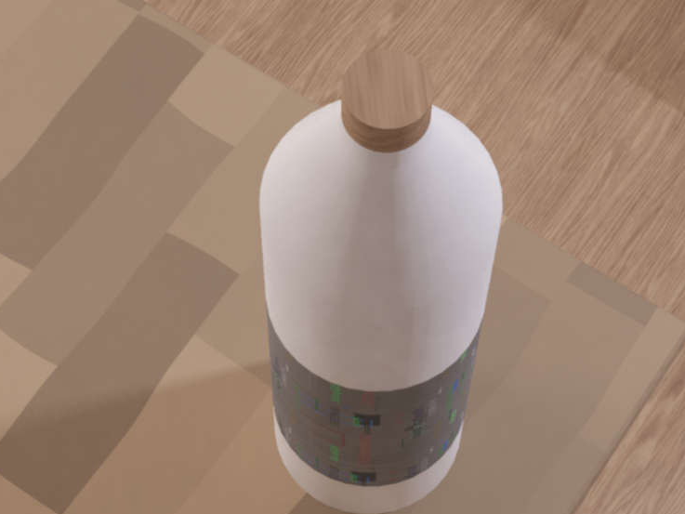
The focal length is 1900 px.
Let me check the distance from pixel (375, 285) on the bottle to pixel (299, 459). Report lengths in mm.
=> 207 mm
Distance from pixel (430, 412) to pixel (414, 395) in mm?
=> 30 mm
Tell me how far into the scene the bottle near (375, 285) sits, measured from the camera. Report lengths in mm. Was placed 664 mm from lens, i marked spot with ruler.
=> 664 mm
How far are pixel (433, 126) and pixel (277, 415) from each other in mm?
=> 240 mm
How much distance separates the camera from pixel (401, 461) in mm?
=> 820 mm
